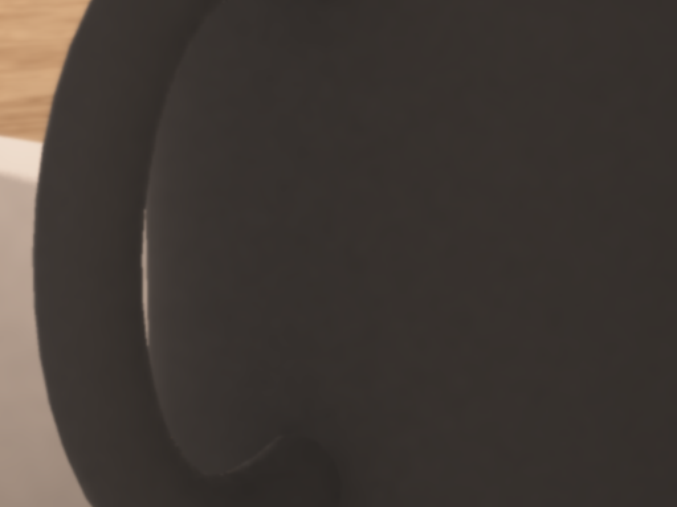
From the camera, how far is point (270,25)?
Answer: 12 inches.
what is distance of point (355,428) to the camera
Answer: 12.3 inches.
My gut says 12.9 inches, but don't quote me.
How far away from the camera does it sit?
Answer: 12.3 inches.
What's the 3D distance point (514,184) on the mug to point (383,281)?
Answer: 0.7 inches.
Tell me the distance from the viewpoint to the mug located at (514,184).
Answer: 11.8 inches.
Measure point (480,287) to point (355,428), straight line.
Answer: 0.8 inches.
